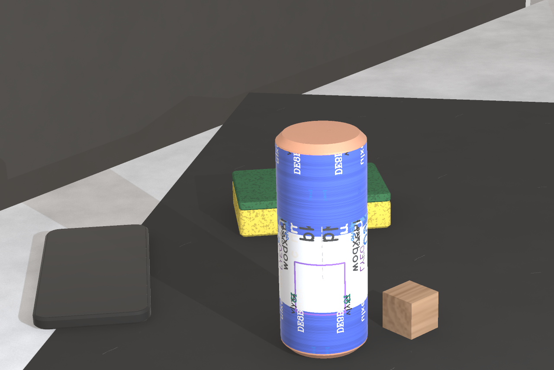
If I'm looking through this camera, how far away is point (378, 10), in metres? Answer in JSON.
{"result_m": 1.855}

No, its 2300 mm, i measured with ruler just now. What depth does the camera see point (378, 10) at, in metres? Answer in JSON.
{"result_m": 2.3}

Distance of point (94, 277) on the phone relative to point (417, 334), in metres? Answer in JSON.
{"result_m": 0.278}

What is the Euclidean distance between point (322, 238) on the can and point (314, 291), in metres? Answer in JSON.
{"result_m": 0.042}

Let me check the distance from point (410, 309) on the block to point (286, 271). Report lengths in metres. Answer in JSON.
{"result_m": 0.103}

